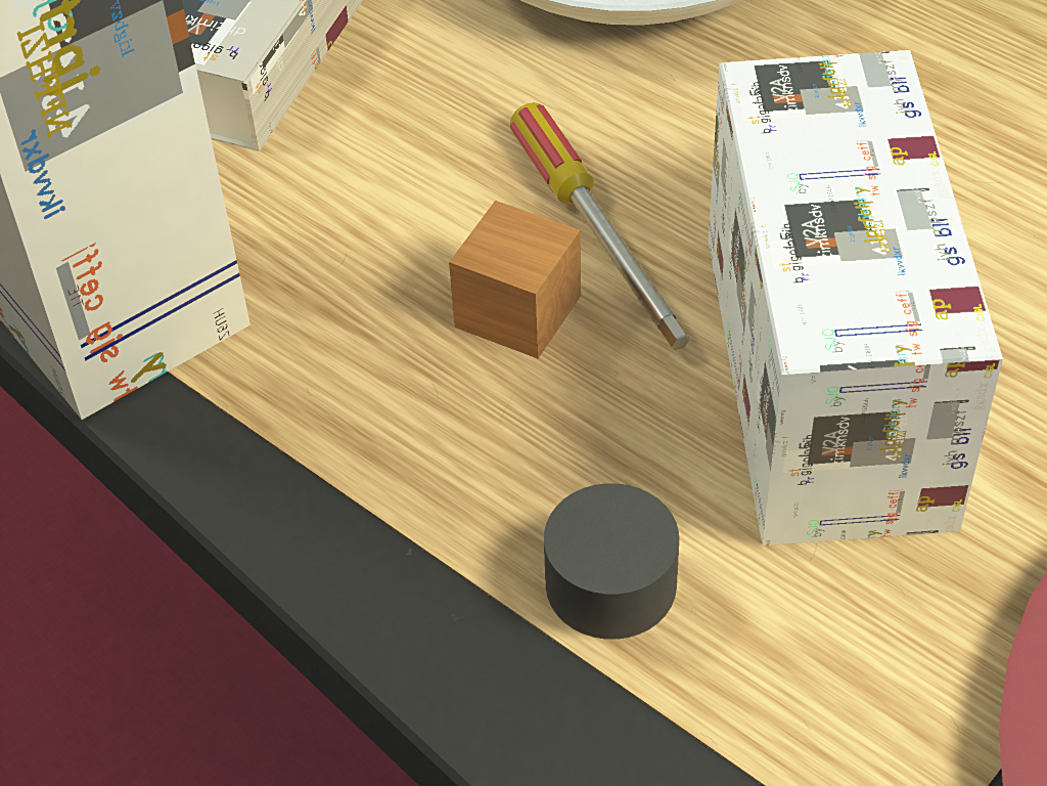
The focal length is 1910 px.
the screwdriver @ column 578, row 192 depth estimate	66.1 centimeters
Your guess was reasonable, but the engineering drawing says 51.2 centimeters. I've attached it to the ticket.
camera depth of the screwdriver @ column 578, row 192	51.2 centimeters
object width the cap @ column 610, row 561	2.9 centimeters
